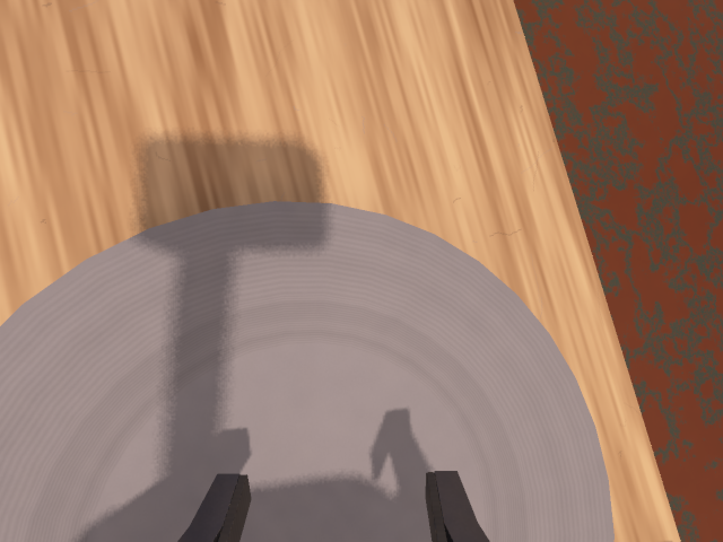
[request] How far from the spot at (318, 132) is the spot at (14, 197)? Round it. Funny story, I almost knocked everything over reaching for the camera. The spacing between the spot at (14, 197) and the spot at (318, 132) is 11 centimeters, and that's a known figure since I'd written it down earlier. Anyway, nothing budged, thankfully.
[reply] 11 centimeters.
